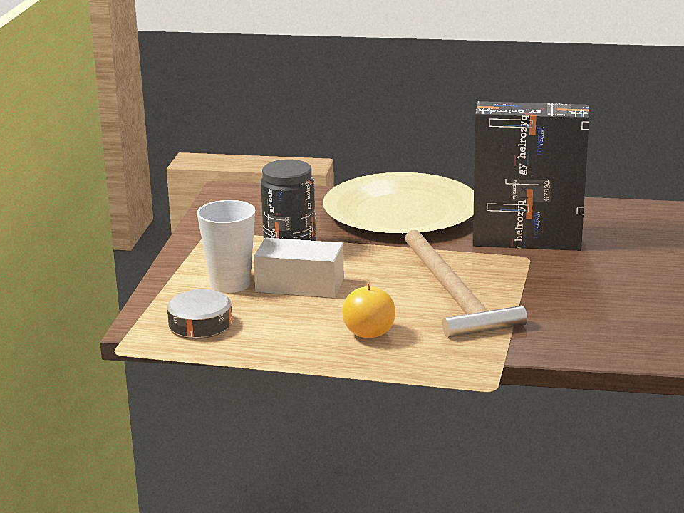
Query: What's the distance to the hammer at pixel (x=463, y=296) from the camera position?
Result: 1.87 m.
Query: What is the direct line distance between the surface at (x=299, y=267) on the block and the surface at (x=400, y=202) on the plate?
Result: 0.36 m.
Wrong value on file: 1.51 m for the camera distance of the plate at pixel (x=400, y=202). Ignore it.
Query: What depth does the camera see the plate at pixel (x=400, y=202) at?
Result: 2.22 m.
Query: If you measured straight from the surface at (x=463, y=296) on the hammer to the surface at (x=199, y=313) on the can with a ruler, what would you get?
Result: 0.36 m.
